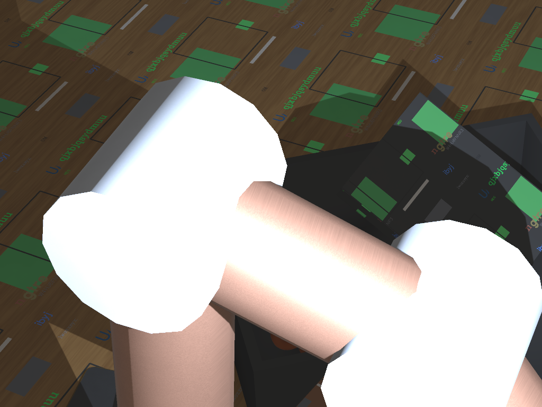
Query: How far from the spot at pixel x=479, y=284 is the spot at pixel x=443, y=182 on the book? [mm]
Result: I'd say 631 mm.
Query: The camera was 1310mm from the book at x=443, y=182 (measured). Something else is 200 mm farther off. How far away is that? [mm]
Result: That would be 1510 mm.
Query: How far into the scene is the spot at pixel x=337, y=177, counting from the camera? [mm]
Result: The depth is 1455 mm.
